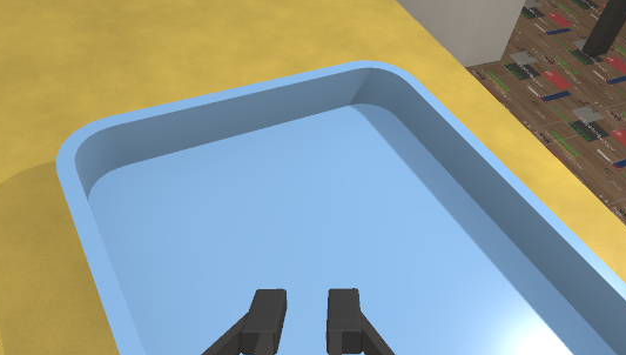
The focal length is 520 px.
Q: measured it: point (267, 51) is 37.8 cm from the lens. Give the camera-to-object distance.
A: 37.8 cm
